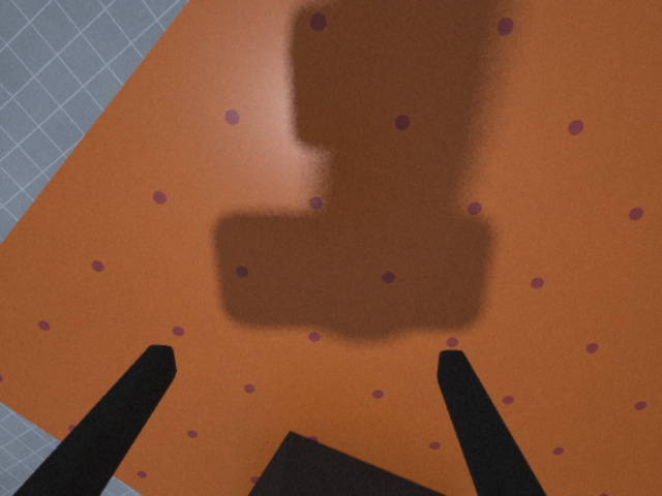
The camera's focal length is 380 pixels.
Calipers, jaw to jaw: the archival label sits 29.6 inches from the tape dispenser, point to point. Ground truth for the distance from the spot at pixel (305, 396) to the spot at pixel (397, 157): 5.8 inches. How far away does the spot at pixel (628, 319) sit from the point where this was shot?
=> 7.9 inches
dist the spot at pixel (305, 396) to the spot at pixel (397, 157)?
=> 5.8 inches
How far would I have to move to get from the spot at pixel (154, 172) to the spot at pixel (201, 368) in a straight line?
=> 4.5 inches
